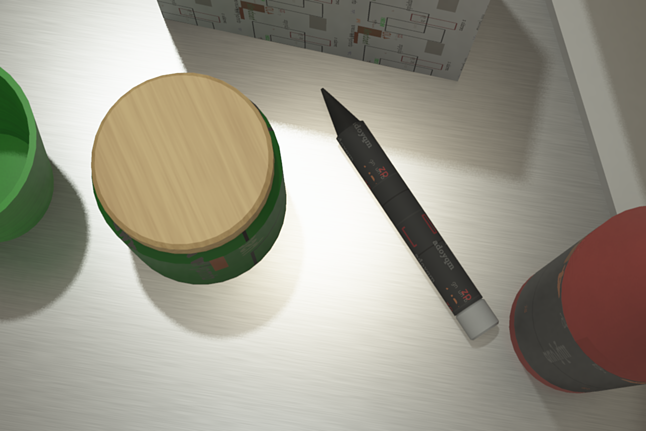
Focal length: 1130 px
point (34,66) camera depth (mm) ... 581
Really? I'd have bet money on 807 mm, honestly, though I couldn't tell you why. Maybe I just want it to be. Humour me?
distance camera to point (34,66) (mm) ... 581
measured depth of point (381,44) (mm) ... 552
